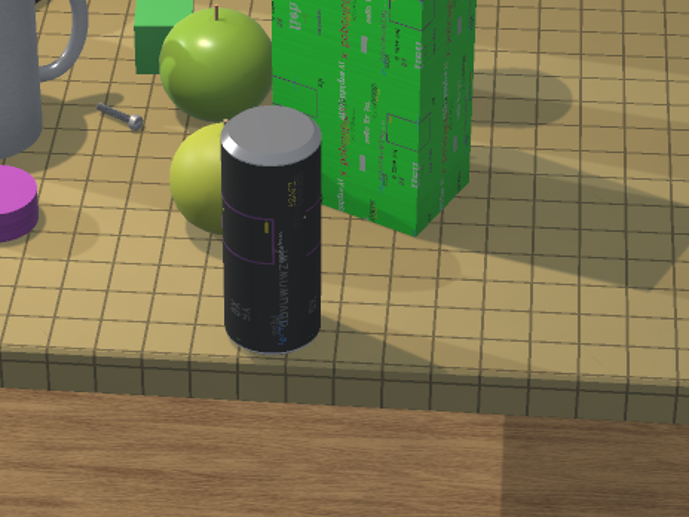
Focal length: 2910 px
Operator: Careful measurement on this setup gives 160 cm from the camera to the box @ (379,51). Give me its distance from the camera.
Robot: 160 cm
